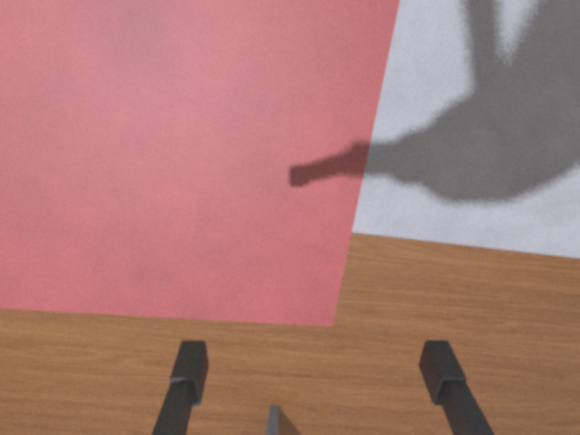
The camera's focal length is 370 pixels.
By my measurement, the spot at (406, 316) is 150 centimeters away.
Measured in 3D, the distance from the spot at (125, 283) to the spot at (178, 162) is 10.6 centimeters.
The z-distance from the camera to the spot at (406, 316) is 150 centimeters.
